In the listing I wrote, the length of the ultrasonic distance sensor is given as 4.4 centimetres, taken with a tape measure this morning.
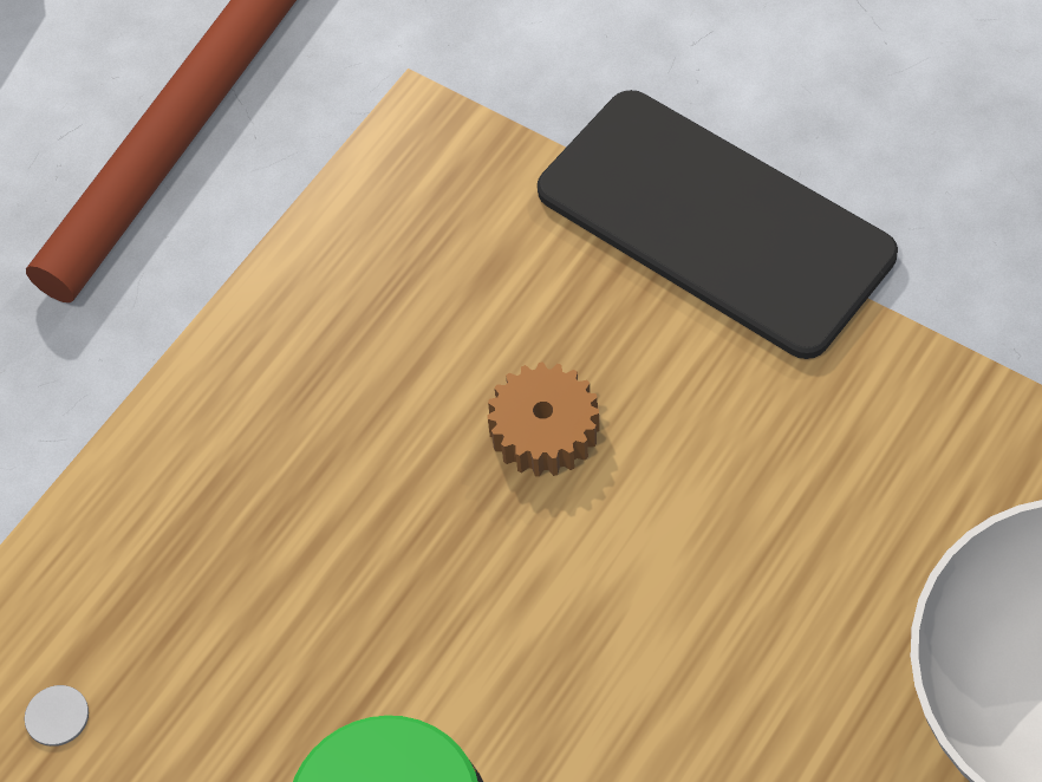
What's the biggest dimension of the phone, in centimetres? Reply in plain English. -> About 15.5cm.
